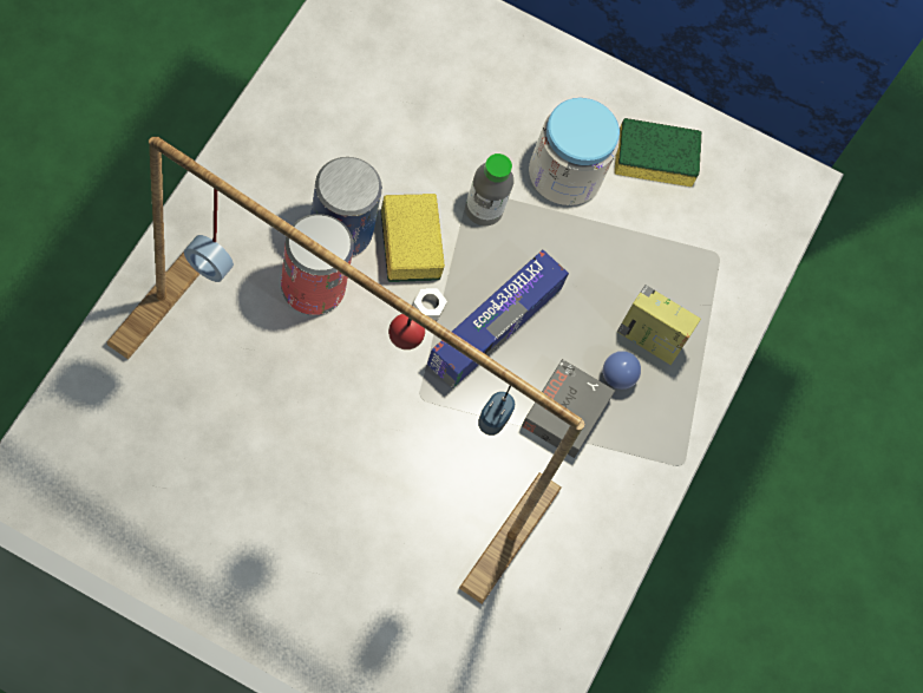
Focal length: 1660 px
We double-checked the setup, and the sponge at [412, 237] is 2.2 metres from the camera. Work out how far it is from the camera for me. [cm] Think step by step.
Distance ~ 220.0 cm (your figure)
So the depth is 220.0 cm.
